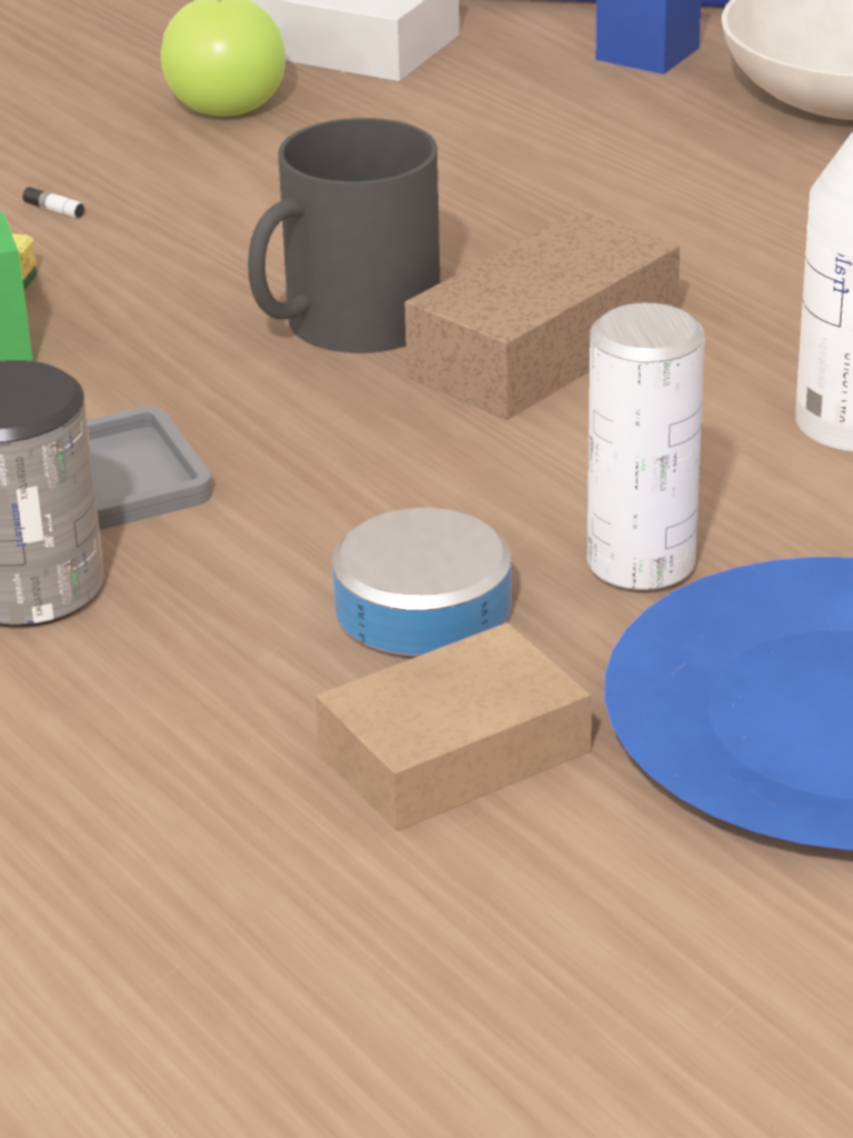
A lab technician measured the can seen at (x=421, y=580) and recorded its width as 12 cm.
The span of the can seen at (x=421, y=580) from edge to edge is 12 cm.
